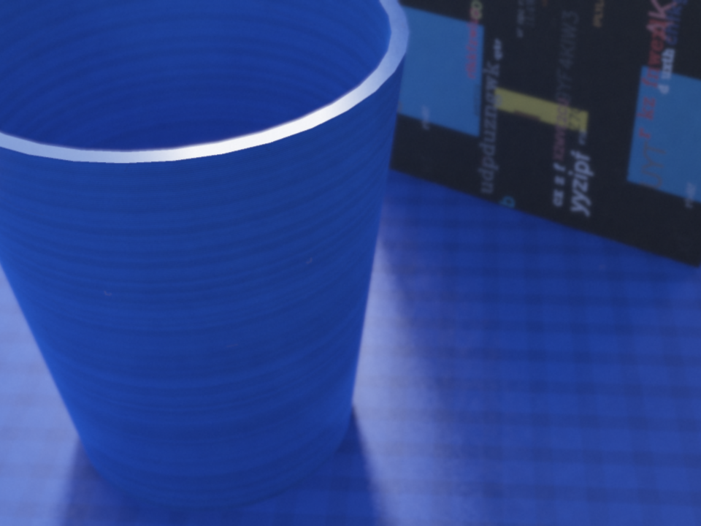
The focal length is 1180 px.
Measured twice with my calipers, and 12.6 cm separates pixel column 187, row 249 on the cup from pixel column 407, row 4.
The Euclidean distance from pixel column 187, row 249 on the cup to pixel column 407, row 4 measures 12.6 cm.
